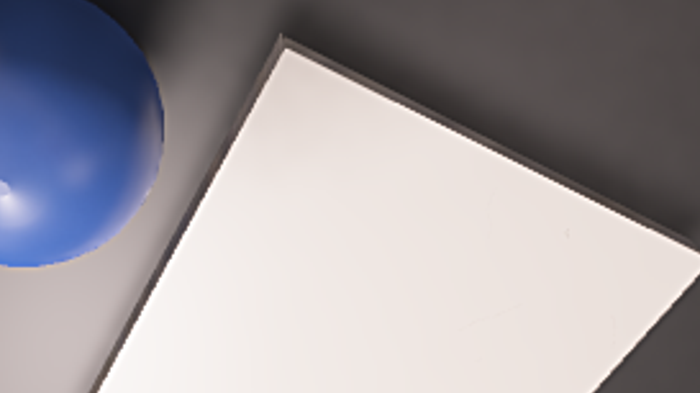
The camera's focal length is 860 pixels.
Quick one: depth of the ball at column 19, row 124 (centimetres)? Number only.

10.1

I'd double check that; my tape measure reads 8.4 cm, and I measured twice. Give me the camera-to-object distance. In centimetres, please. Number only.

8.4

